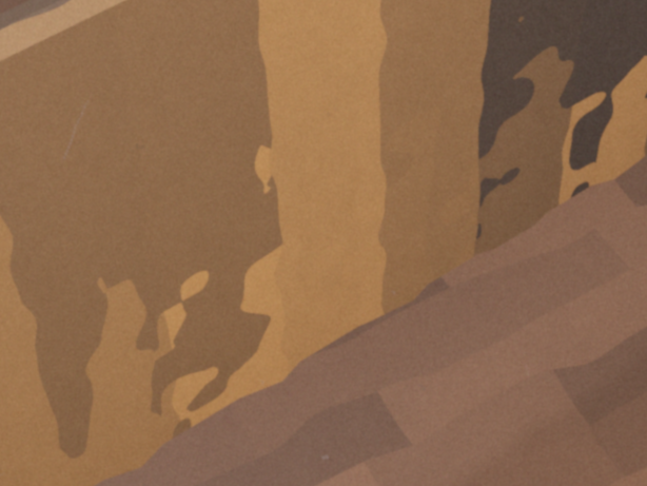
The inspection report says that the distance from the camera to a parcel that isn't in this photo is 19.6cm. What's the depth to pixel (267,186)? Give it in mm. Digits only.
467
